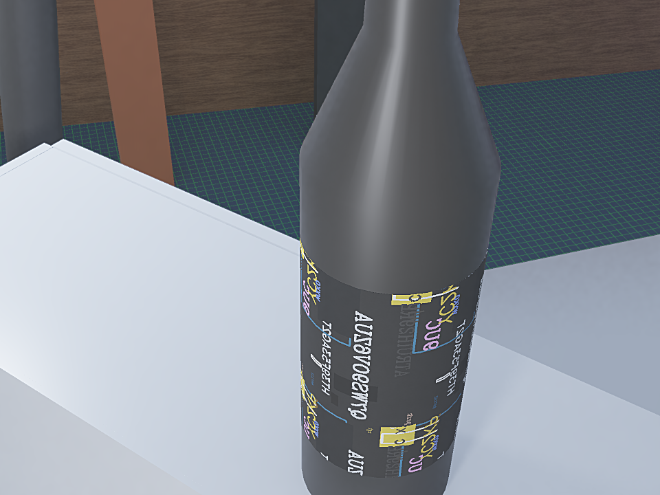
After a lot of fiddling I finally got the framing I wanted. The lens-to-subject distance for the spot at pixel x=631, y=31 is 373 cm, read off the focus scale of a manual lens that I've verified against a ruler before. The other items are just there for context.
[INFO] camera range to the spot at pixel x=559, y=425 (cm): 45
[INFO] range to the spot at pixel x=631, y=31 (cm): 373
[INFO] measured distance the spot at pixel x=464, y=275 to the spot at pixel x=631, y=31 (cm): 379
